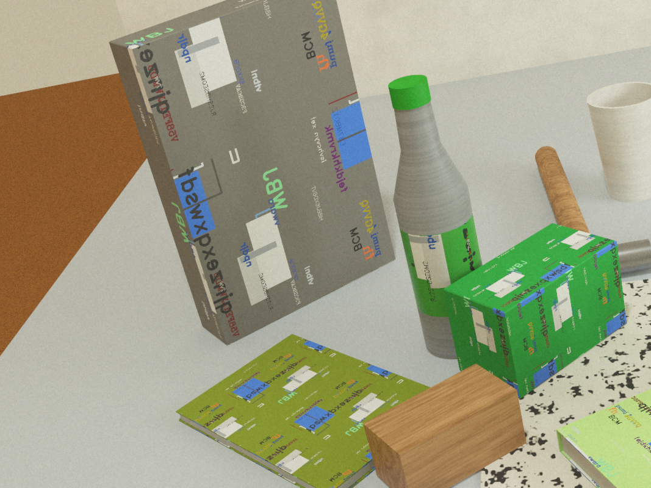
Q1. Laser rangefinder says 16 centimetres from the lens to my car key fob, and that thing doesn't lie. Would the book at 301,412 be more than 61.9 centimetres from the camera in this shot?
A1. Yes.

